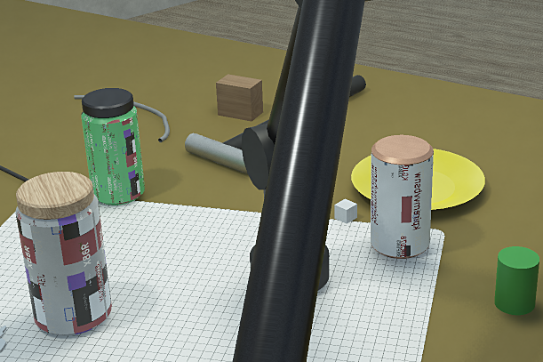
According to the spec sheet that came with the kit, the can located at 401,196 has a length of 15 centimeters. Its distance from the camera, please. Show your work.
Actual size ≈ 15.0 cm (as stated)
Edges: (399, 258), (403, 135)
Apparent size = √((403 − 399)² + (258 − 135)²) = 123 px
Focal length ≈ 980 px
Depth = focal length × actual size / apparent size = 980 × 15.0 / 123 = 119.5 cm
